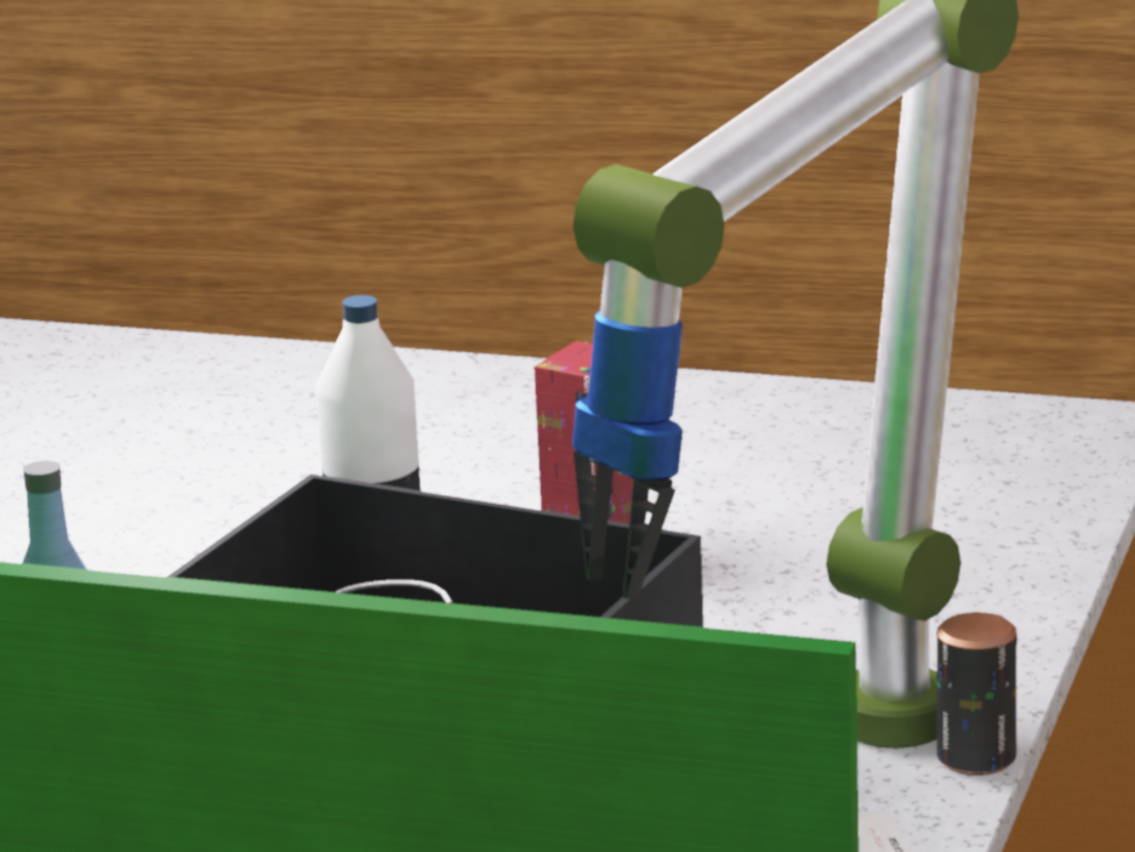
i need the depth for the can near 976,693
2.99 m.
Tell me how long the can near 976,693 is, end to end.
0.13 m.
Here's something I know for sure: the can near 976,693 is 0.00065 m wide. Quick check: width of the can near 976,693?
Roughly 0.07 m. The 0.00065 m figure must have the wrong number or unit.
